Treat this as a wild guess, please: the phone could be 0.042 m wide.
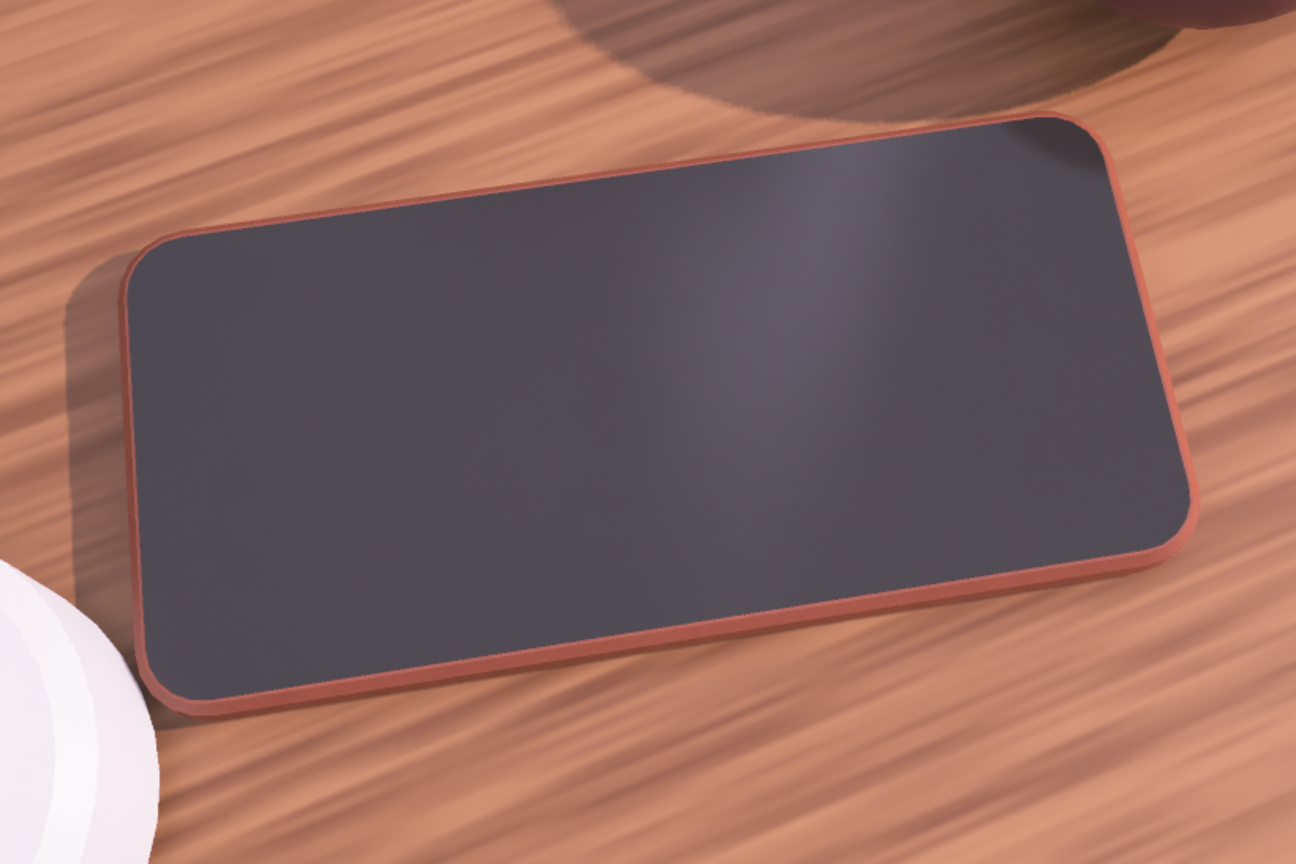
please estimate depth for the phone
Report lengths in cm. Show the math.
Actual size ≈ 7.7 cm
Opposite edges: (602, 172), (679, 645)
Apparent size = sqrt((679 - 602)^2 + (645 - 172)^2) = 479 px
Focal length ≈ 1760 px
Depth = focal length * actual size / apparent size = 1760 * 7.7 / 479 = 28.3 cm
